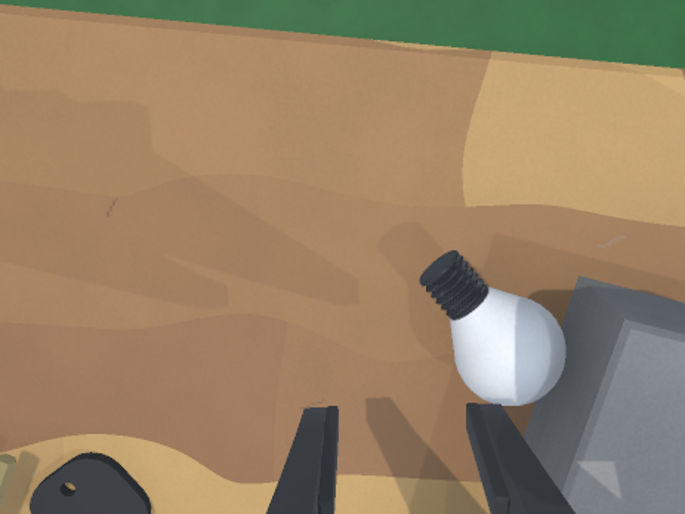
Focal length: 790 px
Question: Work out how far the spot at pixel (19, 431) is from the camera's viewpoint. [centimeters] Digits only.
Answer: 20.8

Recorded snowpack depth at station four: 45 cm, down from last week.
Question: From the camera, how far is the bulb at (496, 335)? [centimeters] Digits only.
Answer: 17.5

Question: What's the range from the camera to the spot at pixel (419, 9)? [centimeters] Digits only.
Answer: 102.6

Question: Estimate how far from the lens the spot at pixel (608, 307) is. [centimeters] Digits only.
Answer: 17

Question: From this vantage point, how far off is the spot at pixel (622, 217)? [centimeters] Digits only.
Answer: 19.2

